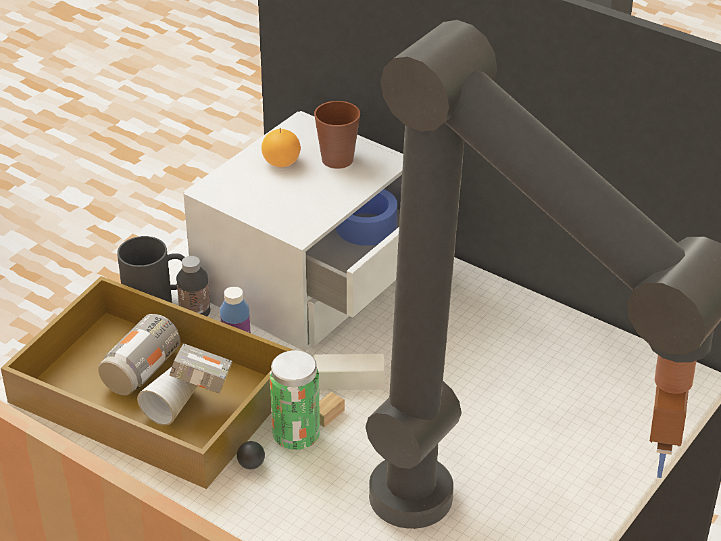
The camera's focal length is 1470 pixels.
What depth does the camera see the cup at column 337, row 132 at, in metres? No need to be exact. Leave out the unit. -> 2.4
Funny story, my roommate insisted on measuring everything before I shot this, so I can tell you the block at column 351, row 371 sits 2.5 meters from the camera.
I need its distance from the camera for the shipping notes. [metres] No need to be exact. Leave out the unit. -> 2.5
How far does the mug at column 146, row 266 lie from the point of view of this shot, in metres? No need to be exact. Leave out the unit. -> 2.6
